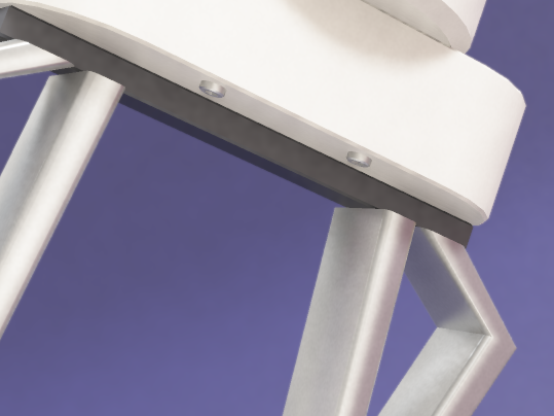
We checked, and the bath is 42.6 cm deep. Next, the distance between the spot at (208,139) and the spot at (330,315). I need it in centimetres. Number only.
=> 4.5
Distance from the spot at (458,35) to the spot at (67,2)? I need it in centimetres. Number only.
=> 7.8
